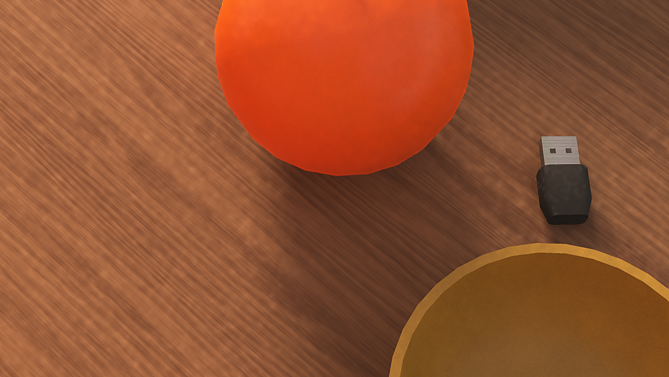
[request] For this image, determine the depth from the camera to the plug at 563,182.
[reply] approx. 340 millimeters
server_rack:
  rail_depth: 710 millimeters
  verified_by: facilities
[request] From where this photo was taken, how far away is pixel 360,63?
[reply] approx. 290 millimeters
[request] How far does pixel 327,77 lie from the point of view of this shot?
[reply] approx. 291 millimeters
